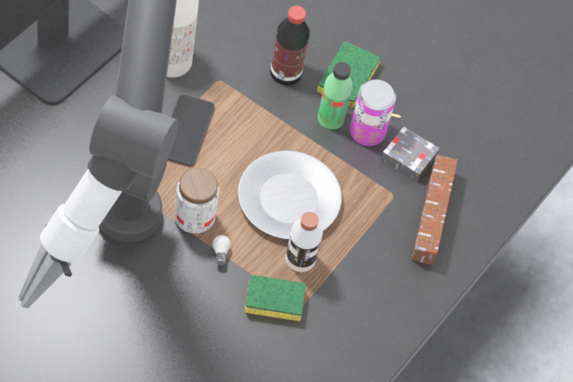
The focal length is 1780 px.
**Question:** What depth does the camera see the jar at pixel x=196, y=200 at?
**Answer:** Roughly 2.96 meters.

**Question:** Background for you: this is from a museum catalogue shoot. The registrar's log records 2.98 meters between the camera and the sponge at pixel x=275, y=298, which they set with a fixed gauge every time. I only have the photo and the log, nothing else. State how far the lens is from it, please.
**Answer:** 2.98 meters.

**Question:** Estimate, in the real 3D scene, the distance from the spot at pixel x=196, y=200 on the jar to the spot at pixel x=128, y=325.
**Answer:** Roughly 0.24 meters.

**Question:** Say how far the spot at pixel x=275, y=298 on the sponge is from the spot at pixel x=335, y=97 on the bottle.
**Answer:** Roughly 0.39 meters.

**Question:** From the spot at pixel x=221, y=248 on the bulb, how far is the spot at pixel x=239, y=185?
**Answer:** Roughly 0.14 meters.

